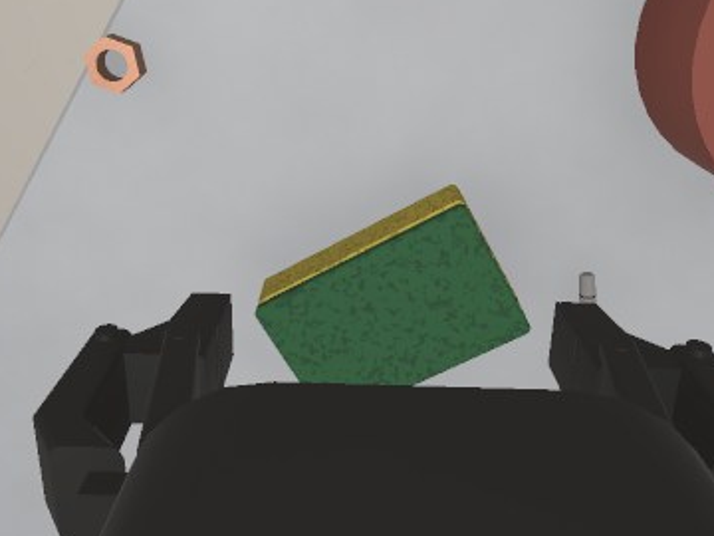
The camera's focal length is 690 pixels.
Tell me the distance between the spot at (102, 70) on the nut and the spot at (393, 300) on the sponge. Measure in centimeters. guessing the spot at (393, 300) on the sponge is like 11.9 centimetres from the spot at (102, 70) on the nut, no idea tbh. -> 14.4
